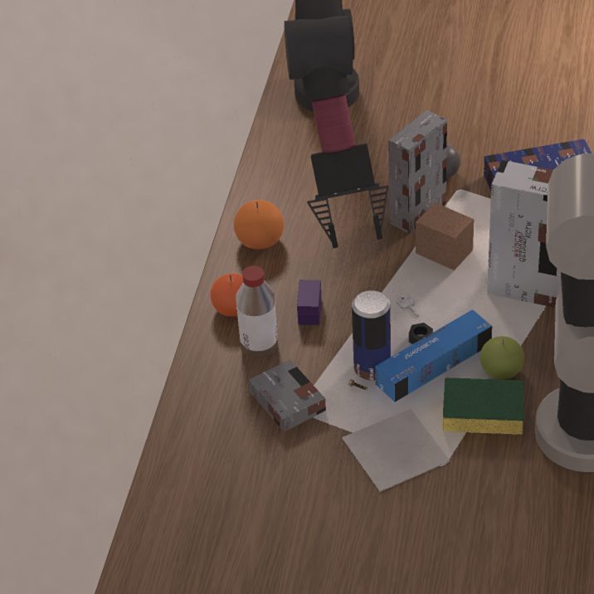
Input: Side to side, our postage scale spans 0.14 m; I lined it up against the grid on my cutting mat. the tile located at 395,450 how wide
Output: Approximately 0.11 m.
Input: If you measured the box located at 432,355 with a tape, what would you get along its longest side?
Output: Approximately 0.19 m.
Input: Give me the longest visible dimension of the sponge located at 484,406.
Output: Approximately 0.11 m.
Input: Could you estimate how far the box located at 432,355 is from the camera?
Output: Approximately 2.46 m.
